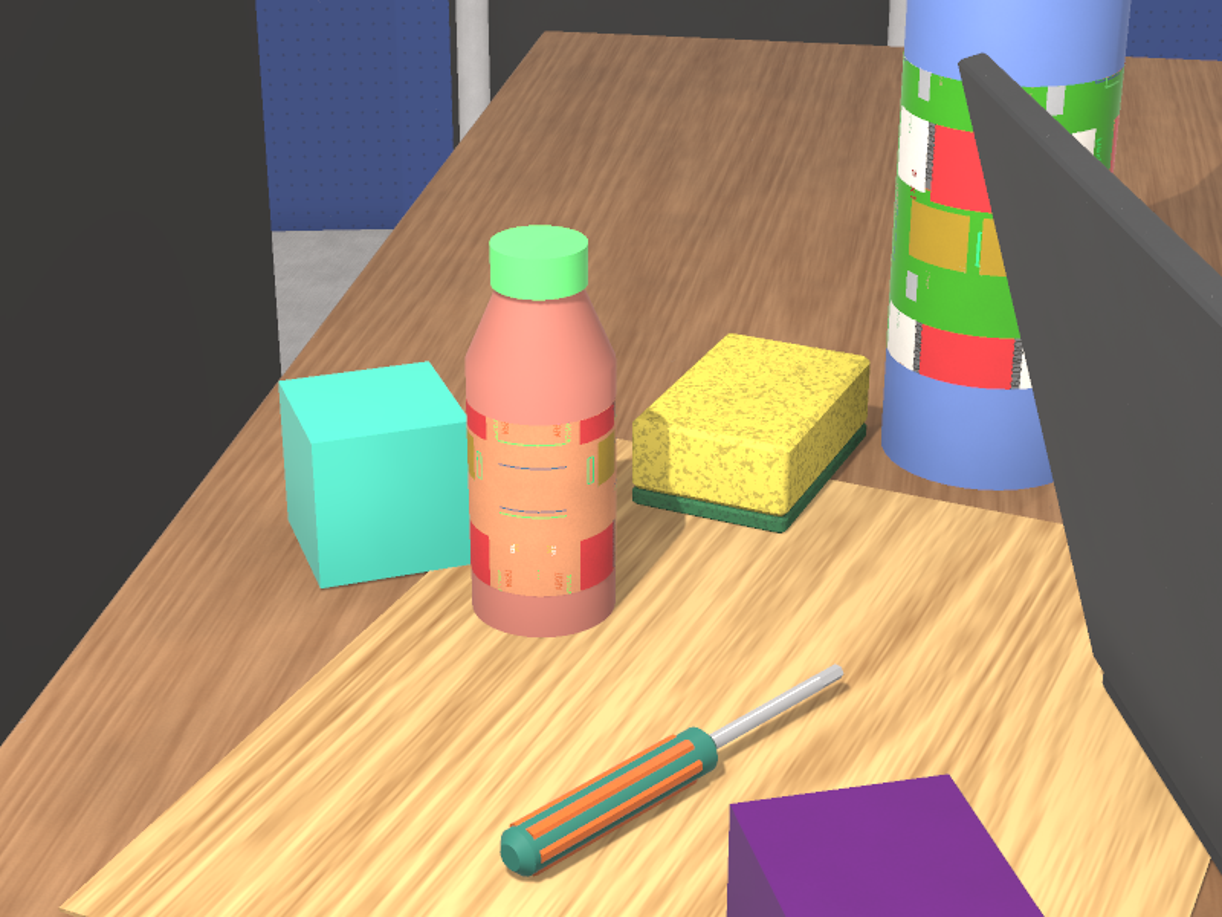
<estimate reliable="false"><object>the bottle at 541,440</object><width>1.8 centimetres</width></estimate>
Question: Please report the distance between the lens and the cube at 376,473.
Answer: ~72 centimetres

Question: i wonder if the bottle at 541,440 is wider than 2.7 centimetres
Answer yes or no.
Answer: yes

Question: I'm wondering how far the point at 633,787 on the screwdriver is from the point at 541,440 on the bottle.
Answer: ~12 centimetres

